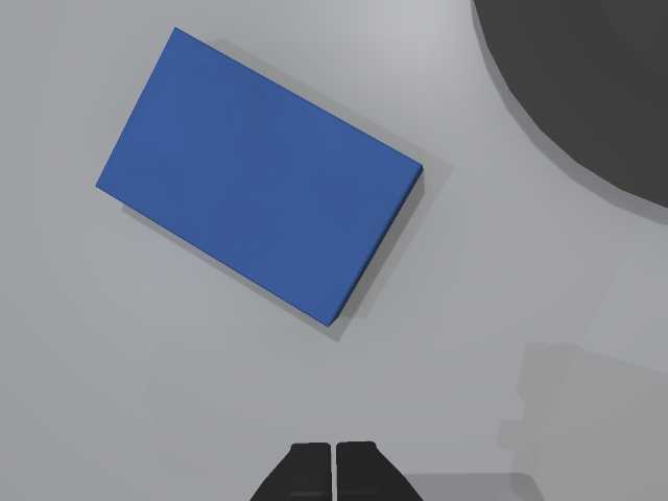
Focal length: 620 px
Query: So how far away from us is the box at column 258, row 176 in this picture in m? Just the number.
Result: 0.241
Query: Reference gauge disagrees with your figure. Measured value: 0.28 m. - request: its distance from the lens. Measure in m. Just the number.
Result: 0.28
